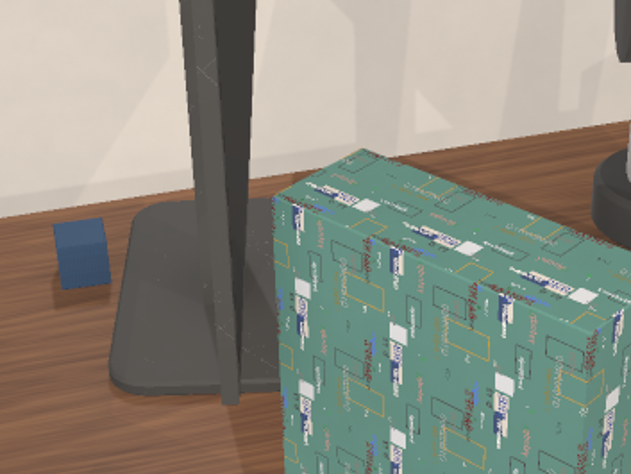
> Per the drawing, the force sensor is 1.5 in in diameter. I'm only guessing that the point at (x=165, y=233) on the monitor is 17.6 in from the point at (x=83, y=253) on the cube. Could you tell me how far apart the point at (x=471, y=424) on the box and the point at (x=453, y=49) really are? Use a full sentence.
Going straight from the point at (x=471, y=424) on the box to the point at (x=453, y=49) covers 31.2 in.
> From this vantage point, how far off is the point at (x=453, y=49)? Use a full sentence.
The z-distance from the camera to the point at (x=453, y=49) is 54 in.
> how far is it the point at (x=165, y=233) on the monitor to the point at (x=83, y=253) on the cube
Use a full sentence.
Going straight from the point at (x=165, y=233) on the monitor to the point at (x=83, y=253) on the cube covers 2.8 in.
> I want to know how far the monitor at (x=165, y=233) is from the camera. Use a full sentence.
The z-distance from the camera to the monitor at (x=165, y=233) is 40.5 in.
